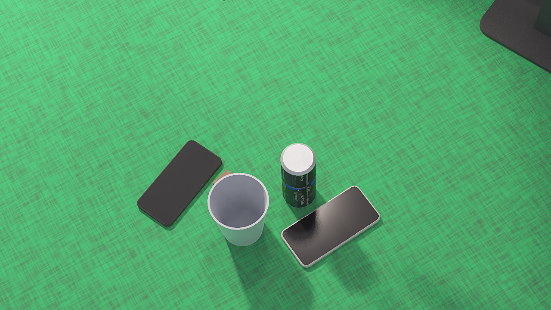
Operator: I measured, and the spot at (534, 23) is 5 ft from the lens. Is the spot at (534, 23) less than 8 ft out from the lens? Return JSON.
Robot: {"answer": true}
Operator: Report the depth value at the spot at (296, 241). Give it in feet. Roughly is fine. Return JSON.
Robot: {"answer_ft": 5}
